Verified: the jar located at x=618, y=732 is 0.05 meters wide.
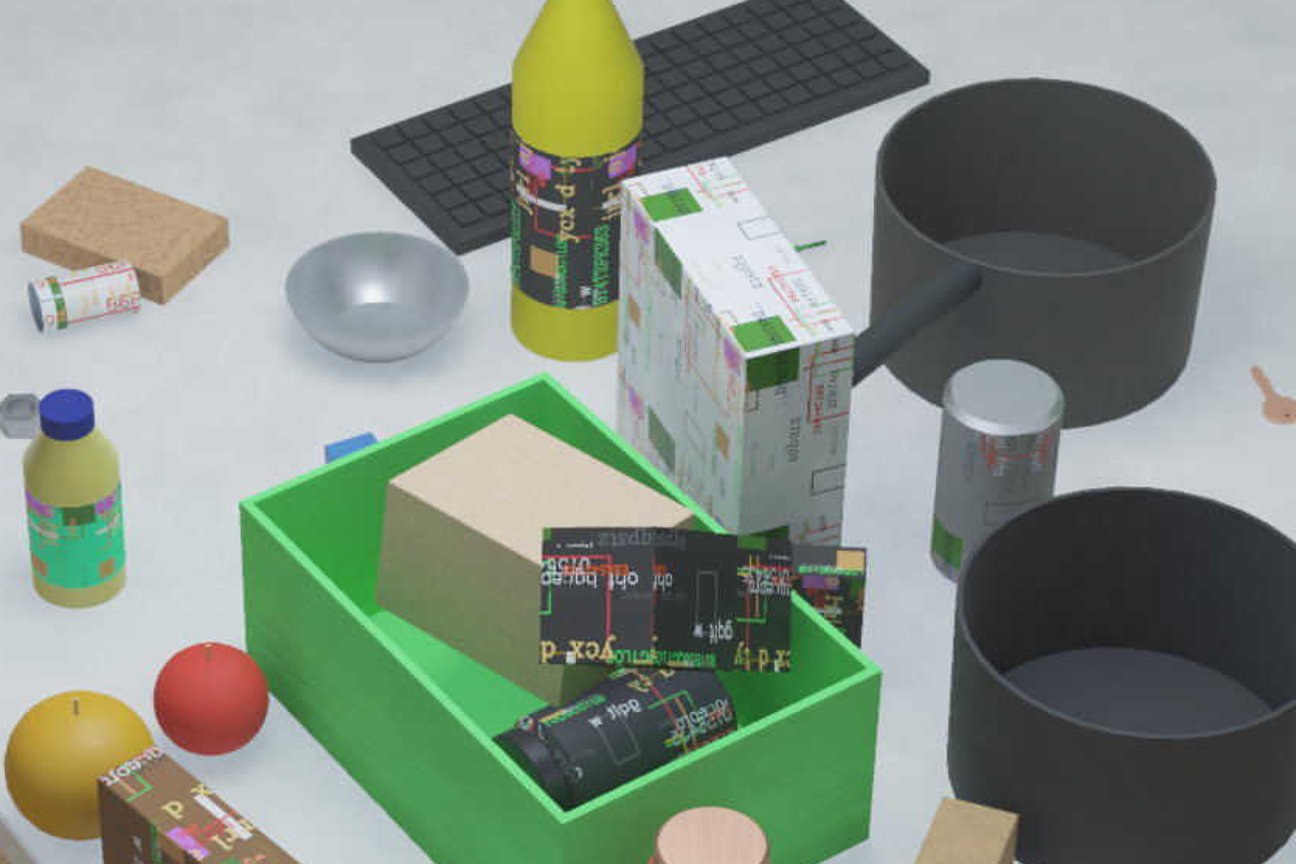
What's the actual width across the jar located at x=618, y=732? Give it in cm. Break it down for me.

True size ≈ 5.0 cm (as stated)
No estimate is needed, so the answer is 5.0 cm.
